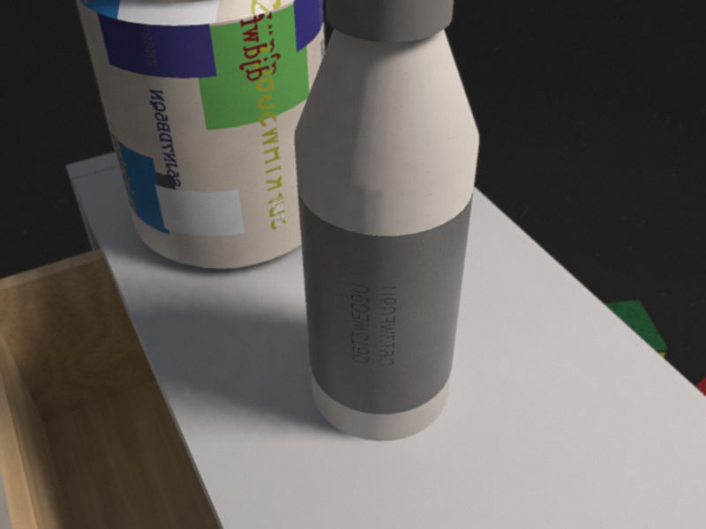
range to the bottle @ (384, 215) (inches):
7.5
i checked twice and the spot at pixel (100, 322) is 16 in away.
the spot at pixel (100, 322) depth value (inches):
16
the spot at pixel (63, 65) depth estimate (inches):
43.1
